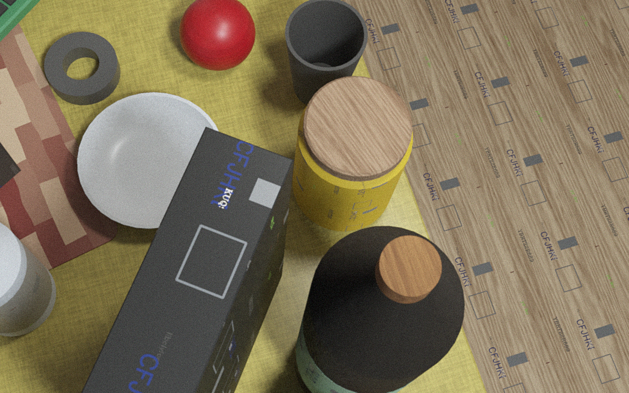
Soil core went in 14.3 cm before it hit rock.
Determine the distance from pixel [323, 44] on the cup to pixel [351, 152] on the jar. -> That's roughly 17.7 cm.
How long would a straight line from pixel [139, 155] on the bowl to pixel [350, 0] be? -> Roughly 124.9 cm in a straight line.
